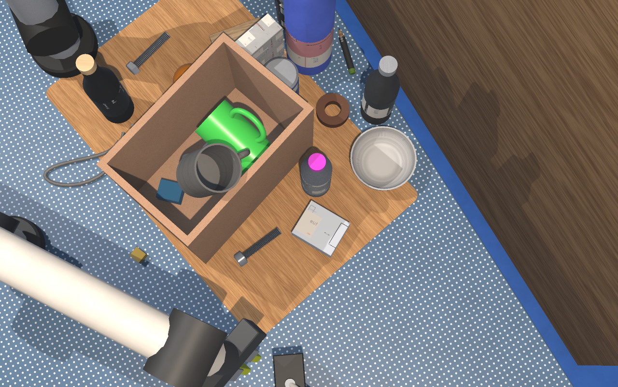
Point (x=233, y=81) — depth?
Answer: Point (x=233, y=81) sits 1455 mm from the camera.
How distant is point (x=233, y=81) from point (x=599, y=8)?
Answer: Measured in 3D, the distance from point (x=599, y=8) to point (x=233, y=81) is 659 mm.
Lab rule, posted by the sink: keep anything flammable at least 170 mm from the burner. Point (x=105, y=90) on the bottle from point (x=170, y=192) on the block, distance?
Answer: The distance from point (x=105, y=90) on the bottle to point (x=170, y=192) on the block is 217 mm.
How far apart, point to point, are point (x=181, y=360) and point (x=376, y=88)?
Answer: The distance from point (x=181, y=360) to point (x=376, y=88) is 584 mm.
